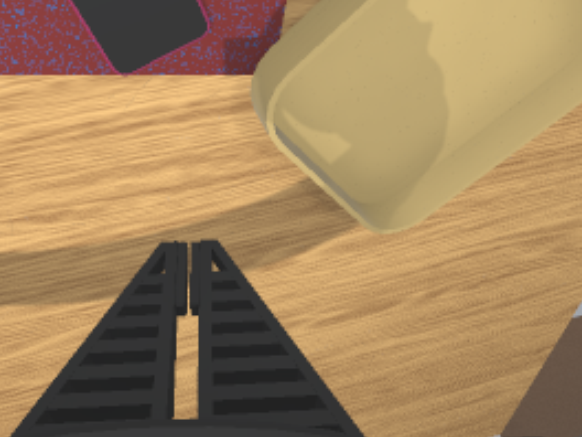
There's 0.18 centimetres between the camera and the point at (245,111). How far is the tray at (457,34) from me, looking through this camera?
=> Approximately 37.8 centimetres.
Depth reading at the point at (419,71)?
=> Approximately 38.9 centimetres.
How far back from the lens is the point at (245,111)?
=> I think there's been a mix-up: it looks like 36.3 centimetres, not 0.18 centimetres.
